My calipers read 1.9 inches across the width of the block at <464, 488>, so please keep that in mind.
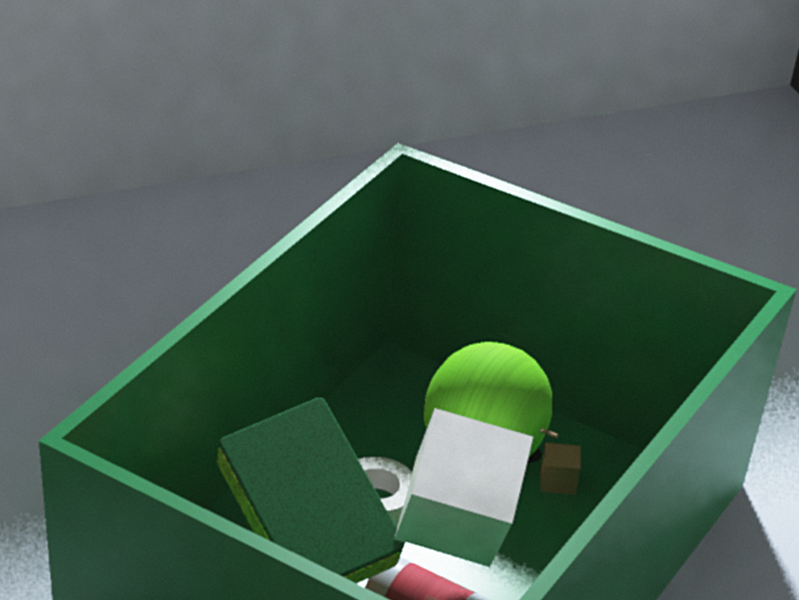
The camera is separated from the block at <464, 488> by 32.1 inches.
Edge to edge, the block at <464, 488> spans 1.9 inches.
